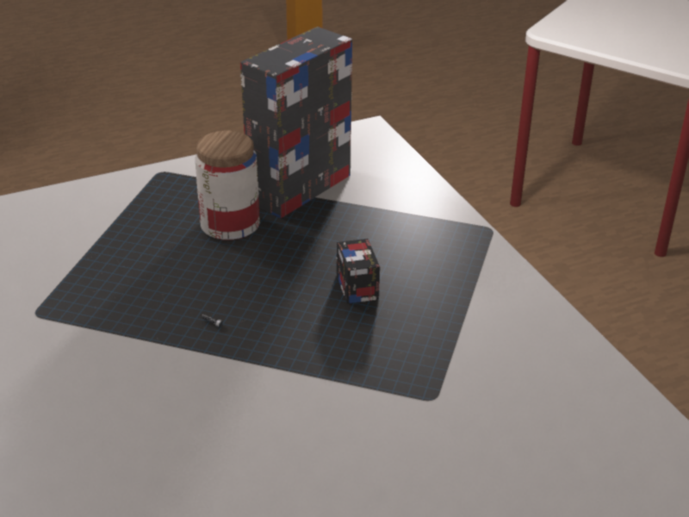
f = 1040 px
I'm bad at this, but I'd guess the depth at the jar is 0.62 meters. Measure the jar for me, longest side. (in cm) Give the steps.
Depth ≈ 136.2 cm
Endpoints: (224, 131), (230, 240)
Apparent span = √((230 - 224)² + (240 - 131)²) = 109 px
Physical span = depth · apparent span / focal length = 136.2 · 109 / 1040 = 14.3 cm
